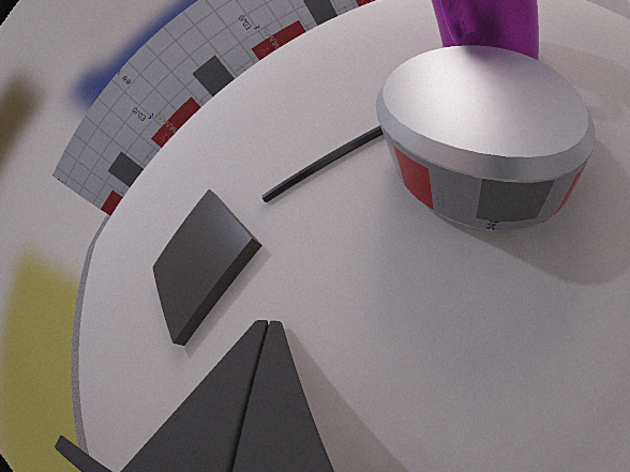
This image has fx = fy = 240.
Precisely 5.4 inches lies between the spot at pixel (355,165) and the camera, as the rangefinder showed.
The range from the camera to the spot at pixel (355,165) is 5.4 inches.
